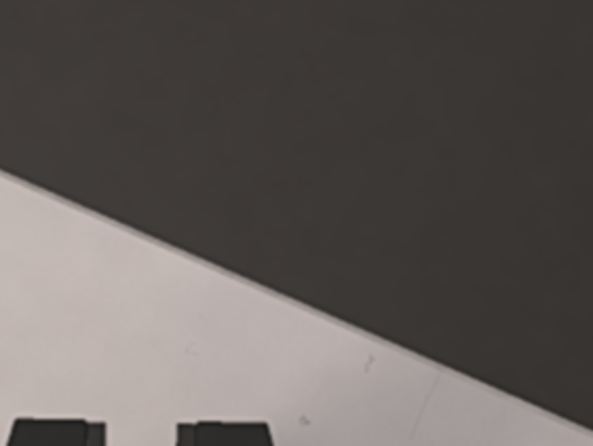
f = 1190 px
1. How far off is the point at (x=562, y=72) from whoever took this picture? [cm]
about 110.4 cm
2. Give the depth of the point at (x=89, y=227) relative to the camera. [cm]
about 36.8 cm
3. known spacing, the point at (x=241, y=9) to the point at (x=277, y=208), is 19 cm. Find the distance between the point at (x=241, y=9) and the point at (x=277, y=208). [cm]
19 cm
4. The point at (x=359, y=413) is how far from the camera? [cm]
about 36.7 cm
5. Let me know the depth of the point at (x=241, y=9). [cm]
about 110.4 cm
